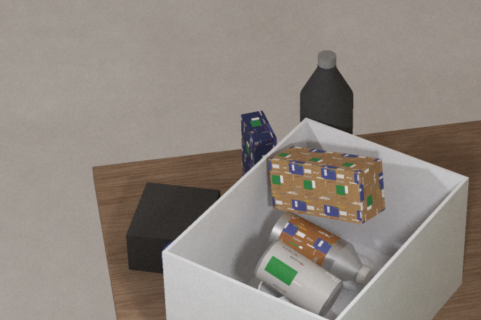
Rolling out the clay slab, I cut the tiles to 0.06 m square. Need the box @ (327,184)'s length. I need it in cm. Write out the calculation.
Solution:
Depth ≈ 278.1 cm
Endpoints: (270, 176), (384, 193)
Apparent size = √((384 - 270)² + (193 - 176)²) = 115 px
Focal length ≈ 1780 px
Actual size = depth · apparent size / focal length = 278.1 · 115 / 1780 = 18.0 cm
